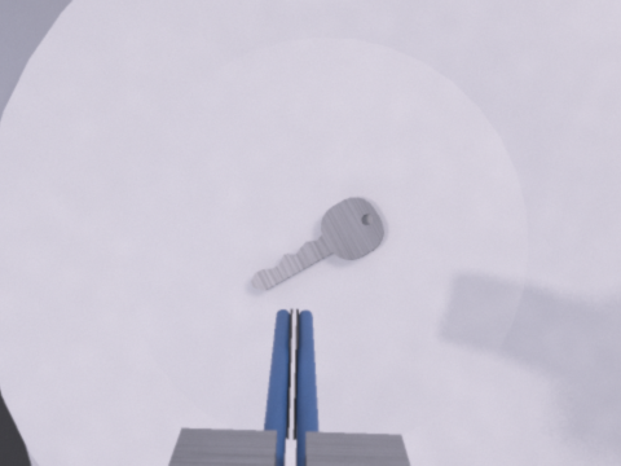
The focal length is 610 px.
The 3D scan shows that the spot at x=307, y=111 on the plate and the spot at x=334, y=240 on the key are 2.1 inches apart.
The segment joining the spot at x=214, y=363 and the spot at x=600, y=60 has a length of 7.2 inches.
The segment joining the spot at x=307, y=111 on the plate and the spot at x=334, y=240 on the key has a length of 2.1 inches.
